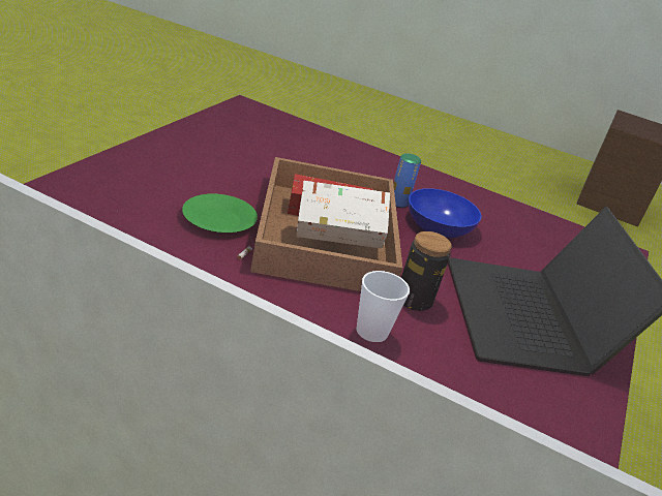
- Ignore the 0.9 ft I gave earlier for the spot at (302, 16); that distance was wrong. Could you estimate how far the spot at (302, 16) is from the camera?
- ~16.3 ft.
